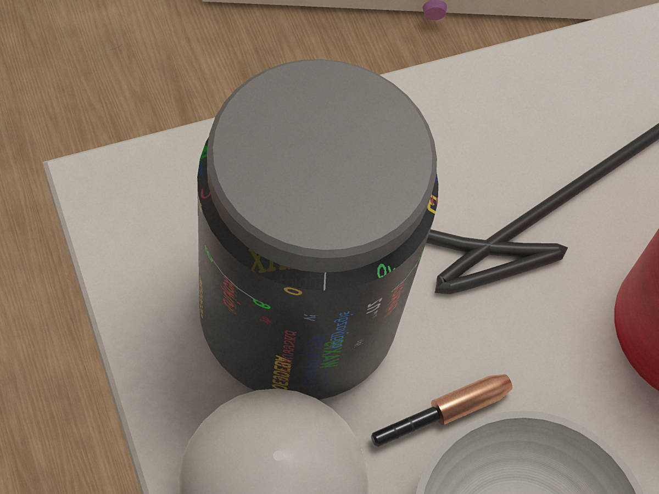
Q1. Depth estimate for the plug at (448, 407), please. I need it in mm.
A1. 532 millimetres

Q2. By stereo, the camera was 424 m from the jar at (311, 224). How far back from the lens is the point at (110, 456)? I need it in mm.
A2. 1242 millimetres

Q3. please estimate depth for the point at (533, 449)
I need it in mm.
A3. 525 millimetres

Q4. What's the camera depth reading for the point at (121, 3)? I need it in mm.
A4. 1482 millimetres

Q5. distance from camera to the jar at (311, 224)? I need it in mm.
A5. That 424 m doesn't fit this picture. I'd estimate 424 millimetres.

